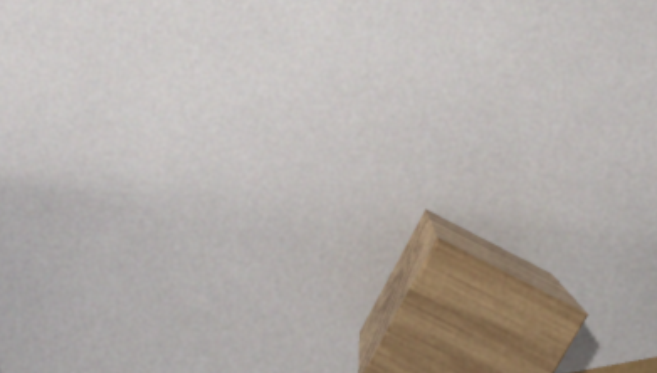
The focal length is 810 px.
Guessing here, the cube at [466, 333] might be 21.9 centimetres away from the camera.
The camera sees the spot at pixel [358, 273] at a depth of 17.5 centimetres.
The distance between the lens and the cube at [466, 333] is 14.4 centimetres.
